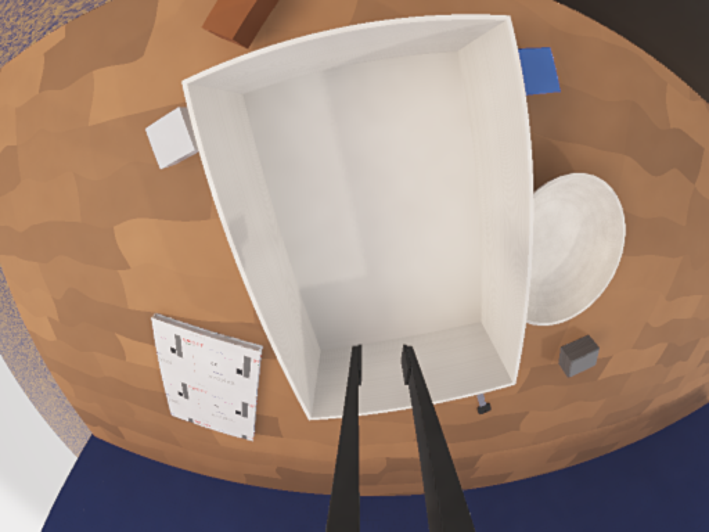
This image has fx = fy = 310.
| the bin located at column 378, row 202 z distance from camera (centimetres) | 23 |
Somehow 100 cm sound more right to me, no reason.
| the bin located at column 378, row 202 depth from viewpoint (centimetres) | 23 |
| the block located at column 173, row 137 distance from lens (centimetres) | 18 |
